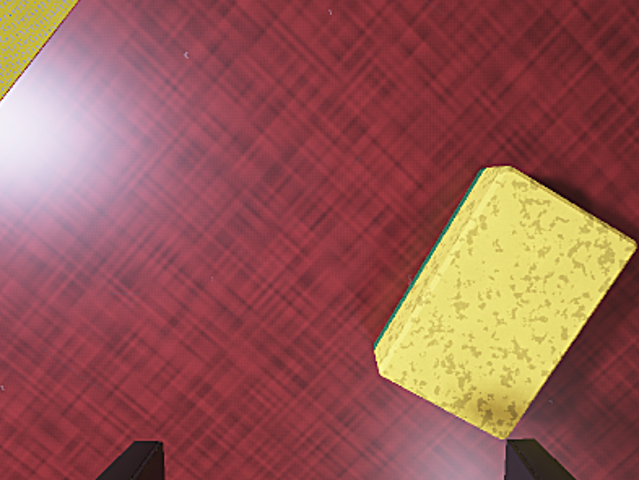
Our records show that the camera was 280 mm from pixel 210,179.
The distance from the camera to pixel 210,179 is 280 mm.
